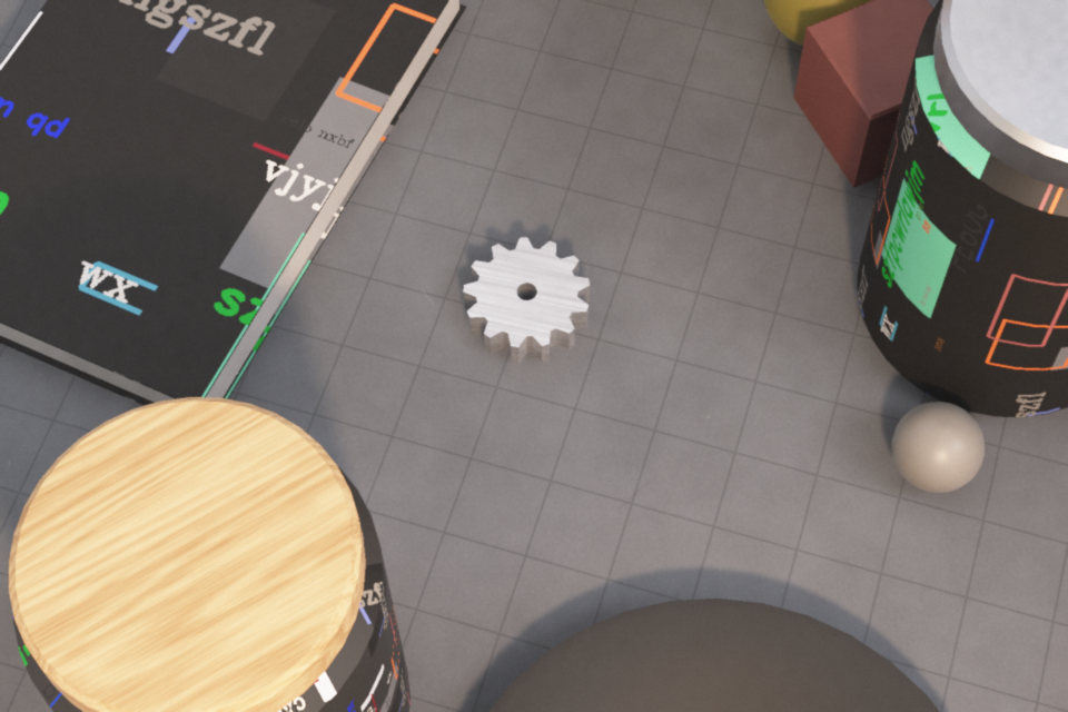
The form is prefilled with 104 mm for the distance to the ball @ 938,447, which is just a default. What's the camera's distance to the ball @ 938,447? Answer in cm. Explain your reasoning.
Physical span ≈ 2.7 cm
Opposite edges: (891, 447), (984, 447)
Apparent span = 984 − 891 = 93 px
Focal length ≈ 1910 px
Distance from the camera = focal length × physical span ÷ apparent span = 1910 × 2.7 ÷ 93 = 55.5 cm
